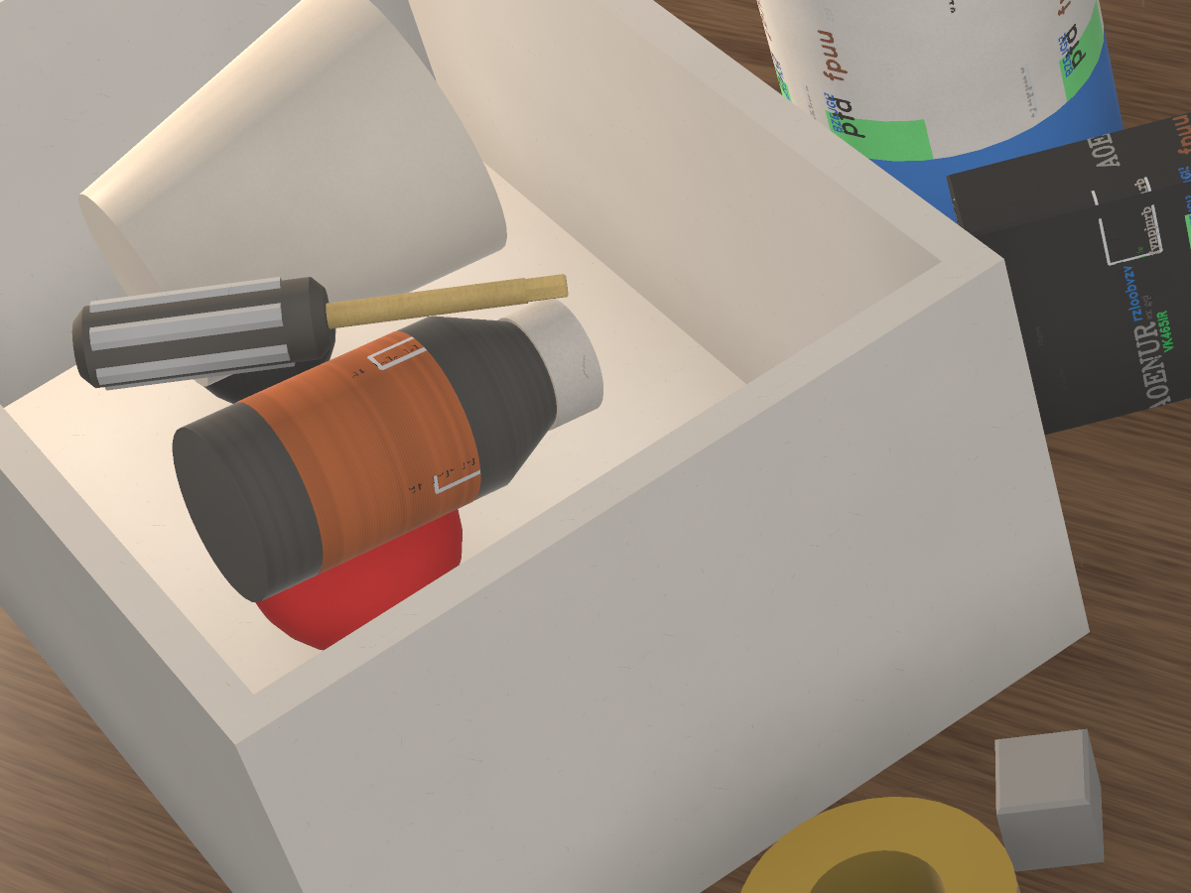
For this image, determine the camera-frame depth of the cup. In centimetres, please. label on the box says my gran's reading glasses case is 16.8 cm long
94.9 cm
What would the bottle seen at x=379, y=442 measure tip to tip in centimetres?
10.5 cm
